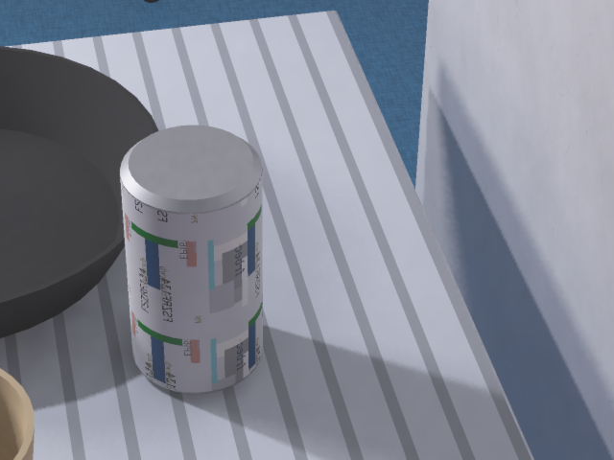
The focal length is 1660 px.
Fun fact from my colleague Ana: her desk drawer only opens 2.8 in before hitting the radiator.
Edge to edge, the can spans 2.5 in.
